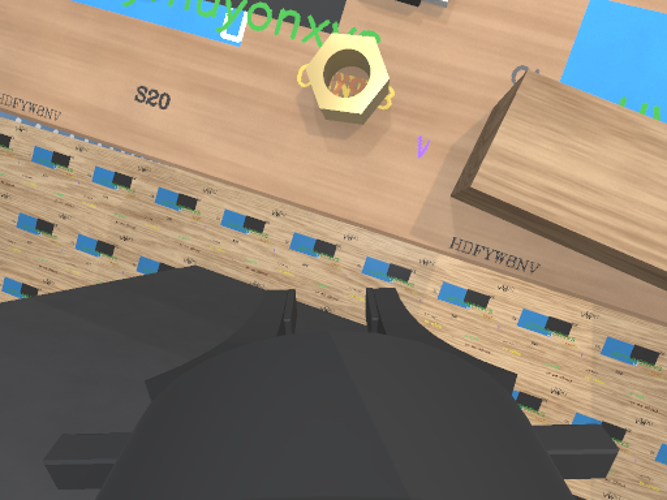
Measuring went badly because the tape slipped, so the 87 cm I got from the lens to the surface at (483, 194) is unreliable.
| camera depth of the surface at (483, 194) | 13 cm. |
